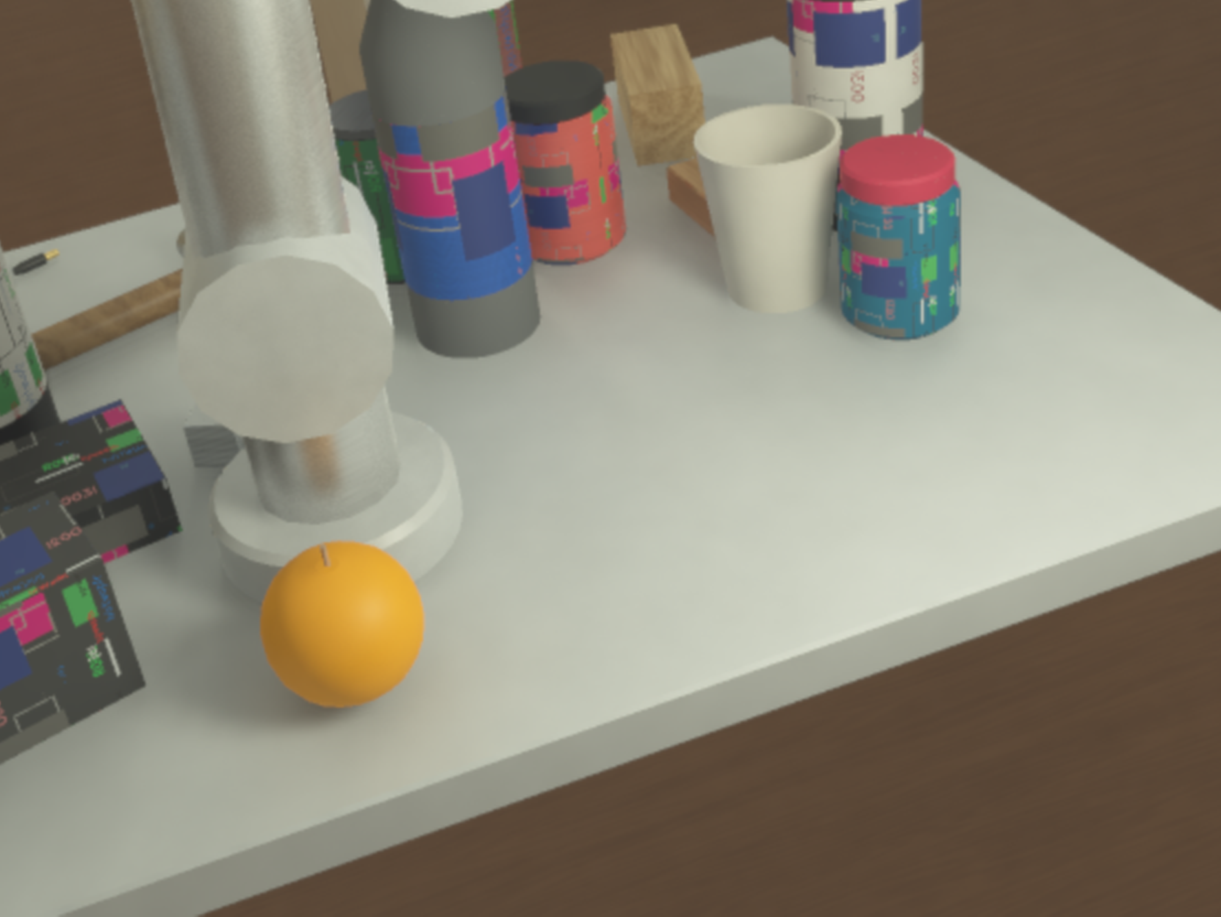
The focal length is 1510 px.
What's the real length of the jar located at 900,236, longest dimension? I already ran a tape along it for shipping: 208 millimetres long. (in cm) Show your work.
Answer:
Real size = 20.8 cm, as given
So the length is 20.8 cm.
